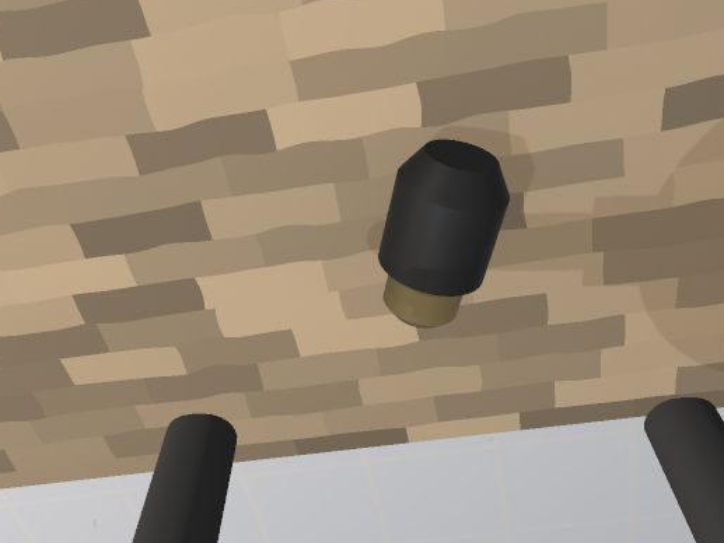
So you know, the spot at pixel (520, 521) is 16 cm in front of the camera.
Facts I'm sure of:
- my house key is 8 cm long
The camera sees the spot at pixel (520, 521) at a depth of 16 cm.
